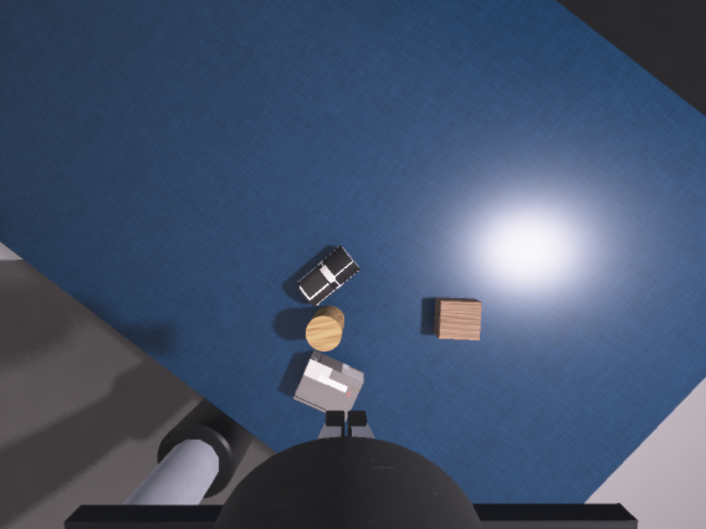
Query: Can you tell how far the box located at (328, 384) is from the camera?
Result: Looks like 343 mm.
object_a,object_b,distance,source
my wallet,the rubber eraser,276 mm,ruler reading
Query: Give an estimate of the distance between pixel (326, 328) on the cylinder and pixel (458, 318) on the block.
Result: Straight line: 134 mm.
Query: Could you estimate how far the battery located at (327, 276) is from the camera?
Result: Depth: 335 mm.
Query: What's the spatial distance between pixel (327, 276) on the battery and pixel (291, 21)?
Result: Roughly 266 mm.
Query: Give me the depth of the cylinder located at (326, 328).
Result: Roughly 313 mm.
